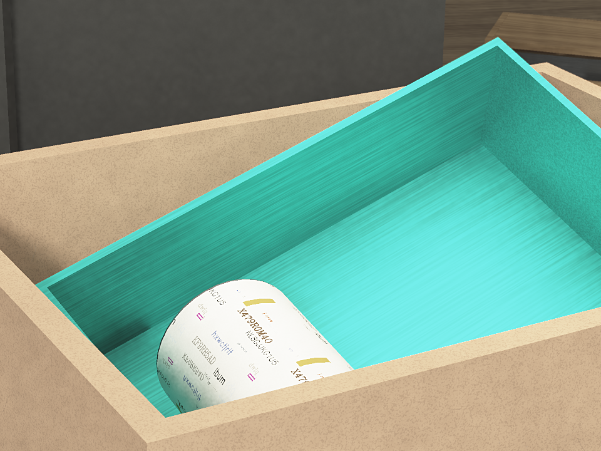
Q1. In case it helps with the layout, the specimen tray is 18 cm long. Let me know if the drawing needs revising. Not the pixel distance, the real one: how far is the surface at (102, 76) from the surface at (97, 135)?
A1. 3.9 cm

